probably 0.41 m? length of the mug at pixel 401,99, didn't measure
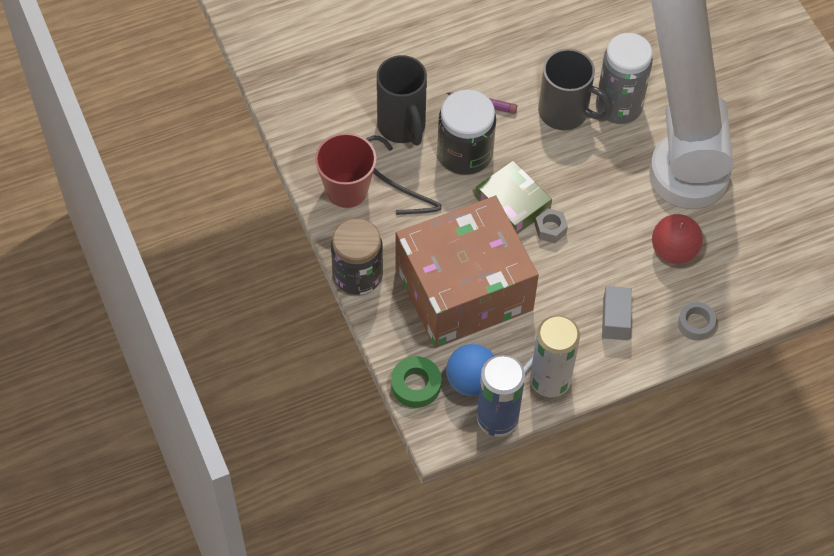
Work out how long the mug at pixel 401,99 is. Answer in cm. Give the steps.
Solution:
Distance from the camera: about 239.7 cm
Endpoints: (401, 55), (401, 142)
Span in the image = 142 - 55 = 87 px
Focal length: about 1760 px
True span = distance from the camera * span in the image / focal length = 239.7 * 87 / 1760 = 11.8 cm
